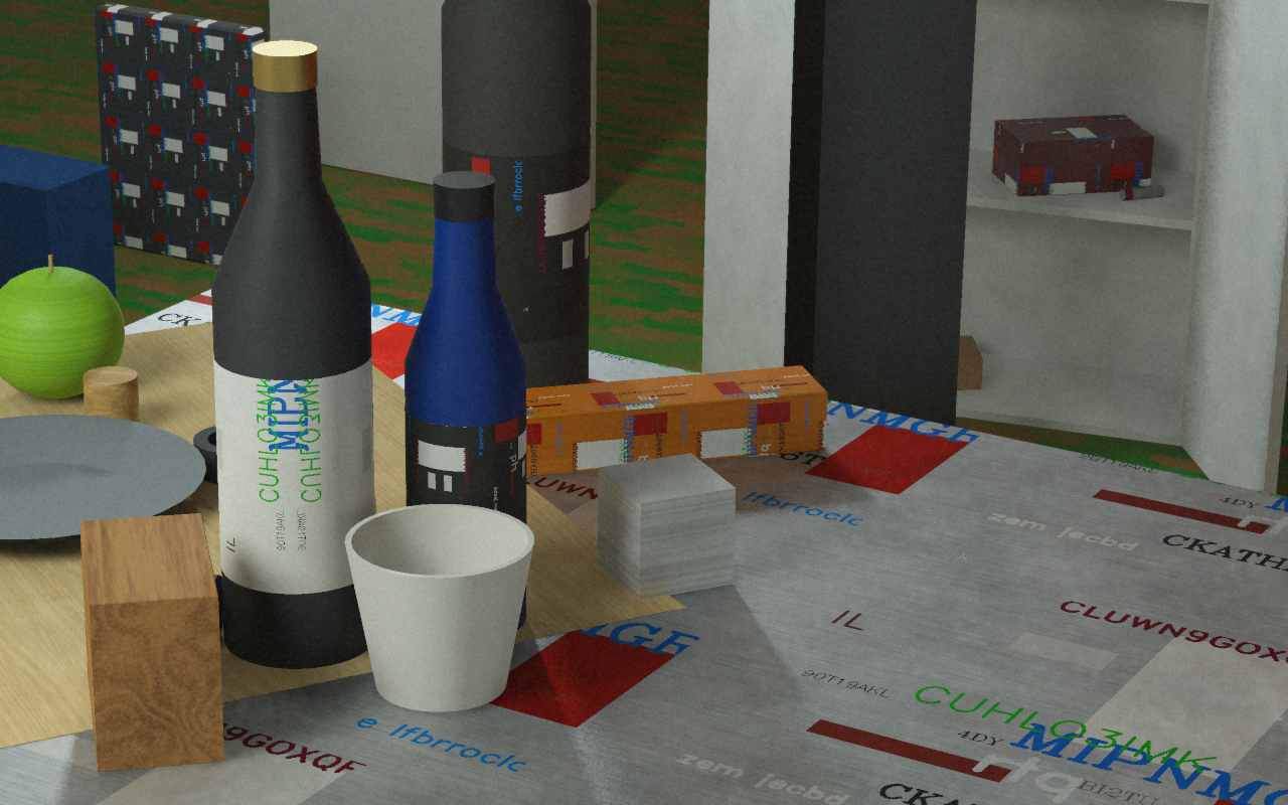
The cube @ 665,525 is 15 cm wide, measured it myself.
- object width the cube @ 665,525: 15 cm.
